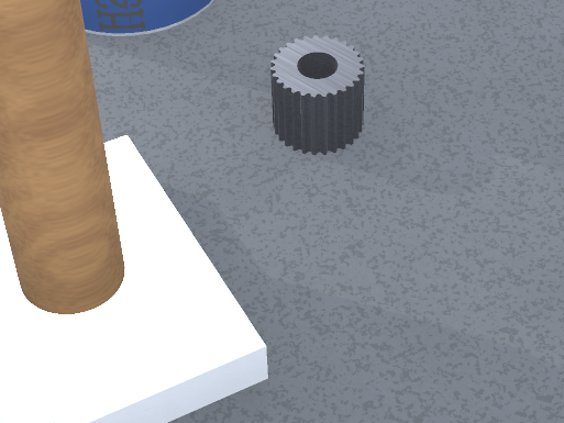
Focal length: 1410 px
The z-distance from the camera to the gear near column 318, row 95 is 33 centimetres.
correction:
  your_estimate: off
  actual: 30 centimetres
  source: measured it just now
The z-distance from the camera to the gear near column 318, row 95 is 30 centimetres.
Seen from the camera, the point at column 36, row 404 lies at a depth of 25 centimetres.
